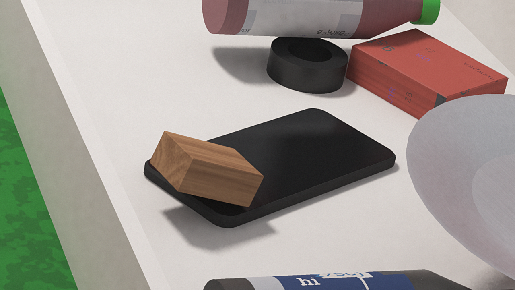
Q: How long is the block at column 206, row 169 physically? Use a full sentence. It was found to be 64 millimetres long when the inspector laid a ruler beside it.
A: The span of the block at column 206, row 169 along its longest direction is 64 millimetres.
